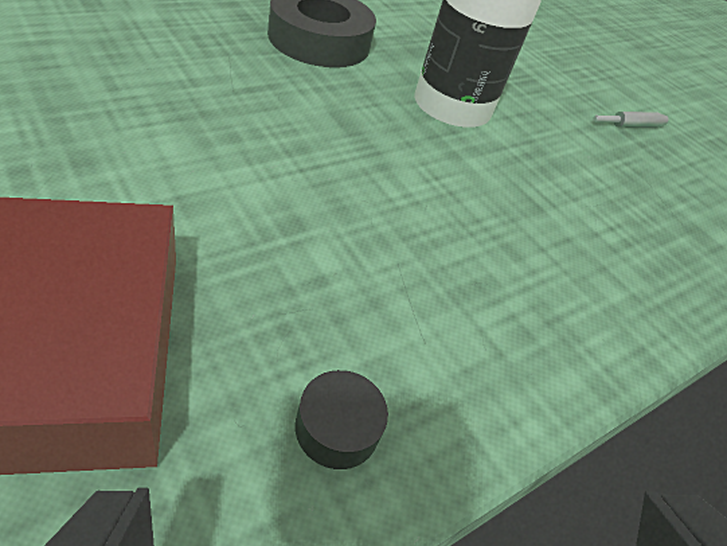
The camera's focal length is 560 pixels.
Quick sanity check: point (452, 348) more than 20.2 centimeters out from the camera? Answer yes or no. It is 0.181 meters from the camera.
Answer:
no
